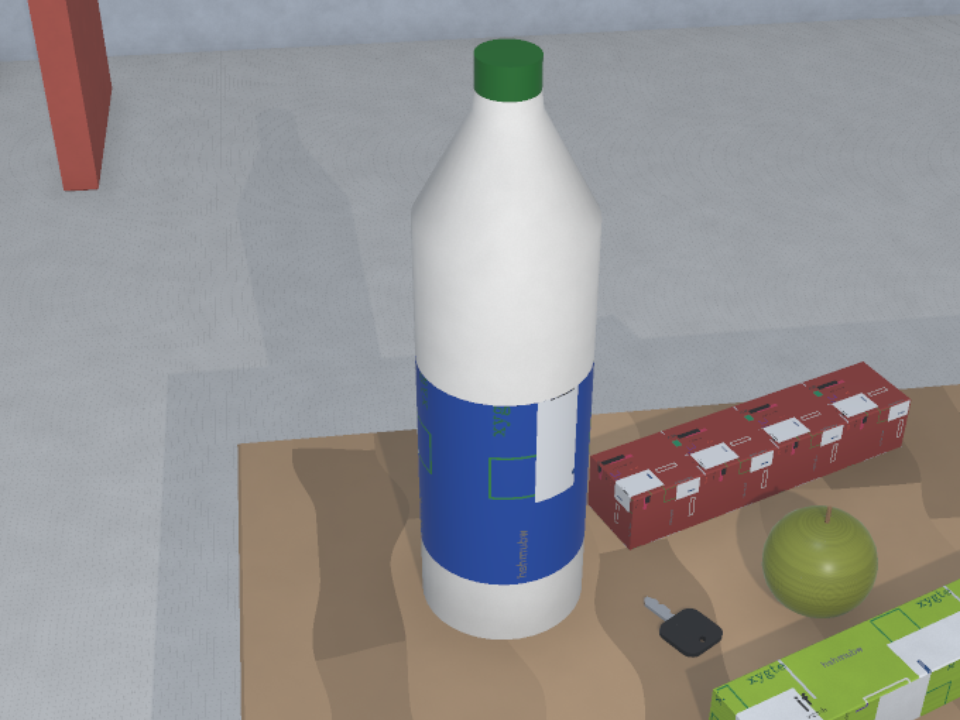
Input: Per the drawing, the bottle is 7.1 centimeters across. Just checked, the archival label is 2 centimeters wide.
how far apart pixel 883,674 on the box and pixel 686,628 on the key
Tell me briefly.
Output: Straight-line distance, pixel 883,674 on the box to pixel 686,628 on the key: 9.4 centimeters.
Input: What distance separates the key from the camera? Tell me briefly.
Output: The key sits 67.2 centimeters from the camera.
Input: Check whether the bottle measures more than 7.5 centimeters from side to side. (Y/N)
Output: N
